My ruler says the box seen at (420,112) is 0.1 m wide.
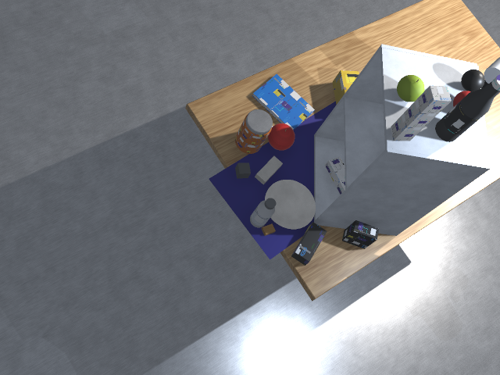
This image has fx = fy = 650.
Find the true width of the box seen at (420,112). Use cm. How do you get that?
Real span = 10.0 cm (from the question)
No estimate is needed, so the answer is 10.0 cm.
